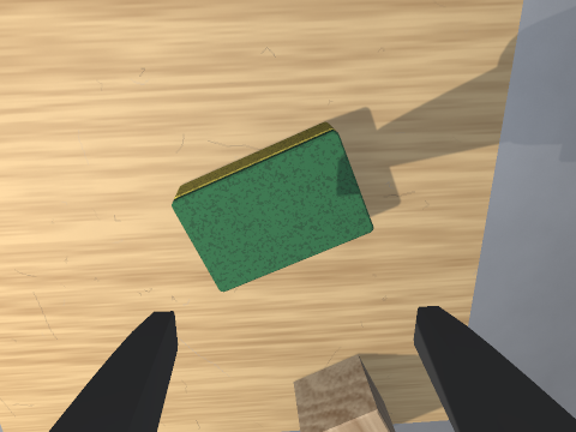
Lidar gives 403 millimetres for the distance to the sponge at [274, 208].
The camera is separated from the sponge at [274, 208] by 403 millimetres.
